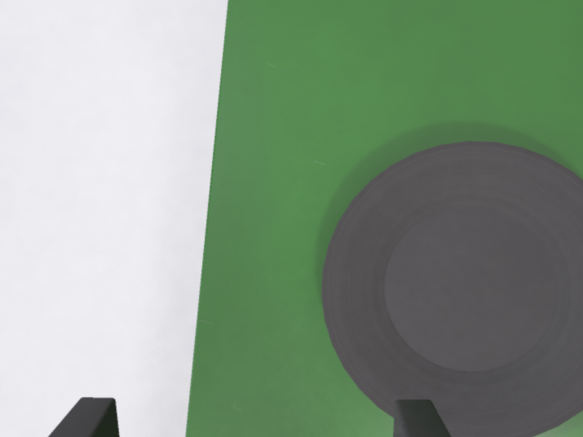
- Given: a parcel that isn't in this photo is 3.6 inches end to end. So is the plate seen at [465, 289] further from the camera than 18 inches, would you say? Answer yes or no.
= no
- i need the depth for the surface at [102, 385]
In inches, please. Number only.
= 47.5
